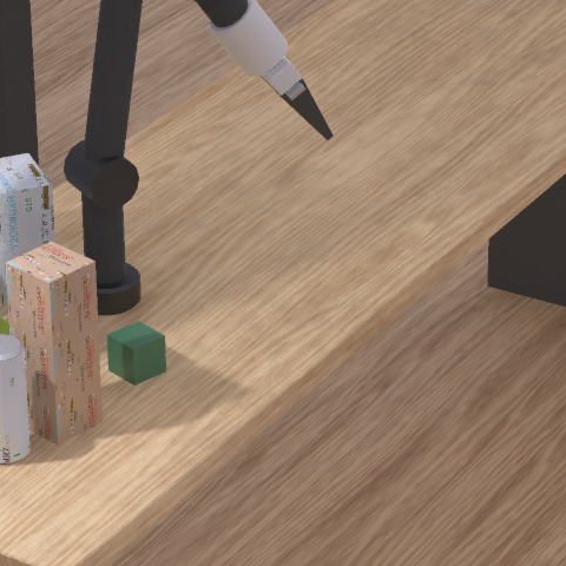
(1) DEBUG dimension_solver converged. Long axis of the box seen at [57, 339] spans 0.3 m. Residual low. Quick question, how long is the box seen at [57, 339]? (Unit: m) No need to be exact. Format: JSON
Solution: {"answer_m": 0.3}
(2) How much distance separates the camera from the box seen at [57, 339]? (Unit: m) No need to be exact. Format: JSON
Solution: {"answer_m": 4.2}
